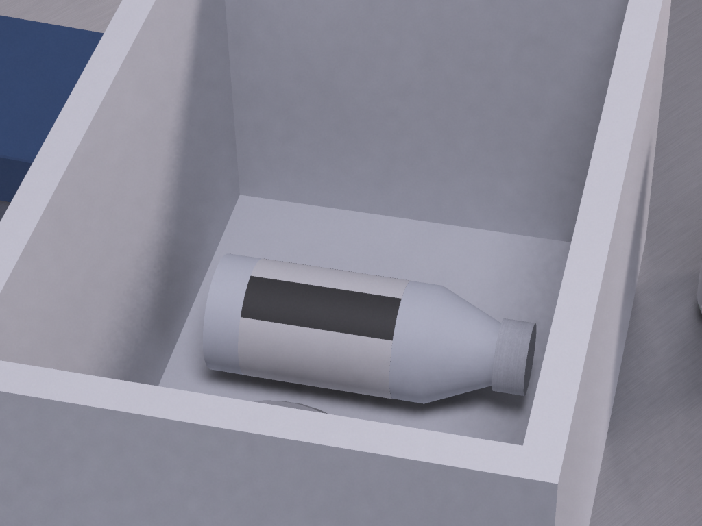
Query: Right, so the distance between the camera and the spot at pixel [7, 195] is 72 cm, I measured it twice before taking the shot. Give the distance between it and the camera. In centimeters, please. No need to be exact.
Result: 72 cm
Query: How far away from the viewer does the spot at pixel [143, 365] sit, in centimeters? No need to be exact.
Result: 63 cm
